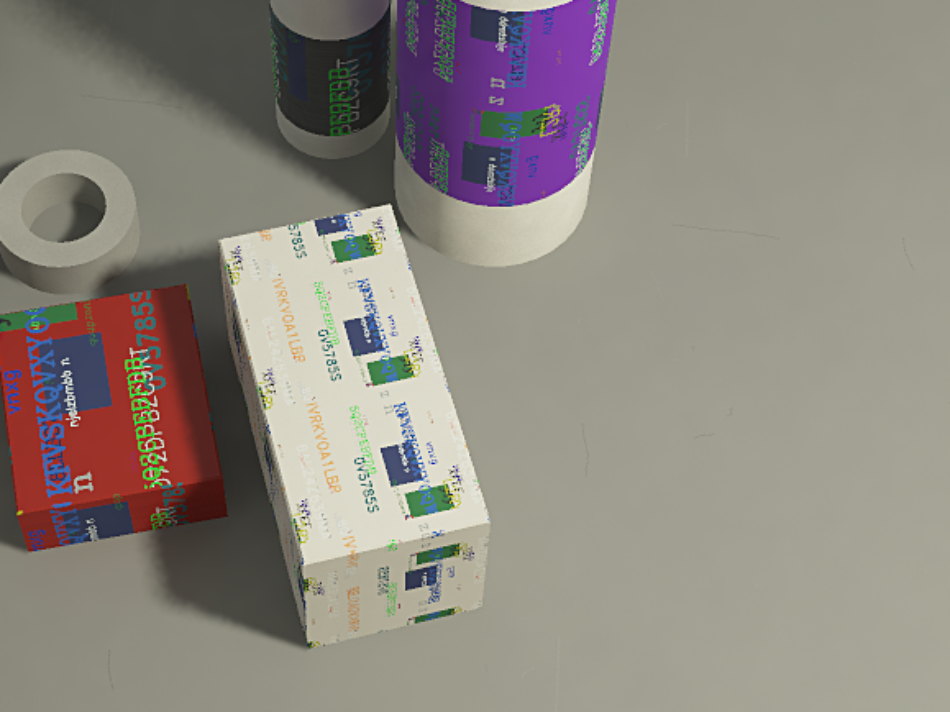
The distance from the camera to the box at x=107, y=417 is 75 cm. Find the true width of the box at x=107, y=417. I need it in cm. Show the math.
Depth = 75.0 cm (given)
Endpoints: (6, 434), (207, 401)
Apparent size = sqrt((207 - 6)^2 + (434 - 401)^2) = 204 px
Focal length ≈ 2130 px
True size = depth * apparent size / focal length = 75.0 * 204 / 2130 = 7.2 cm
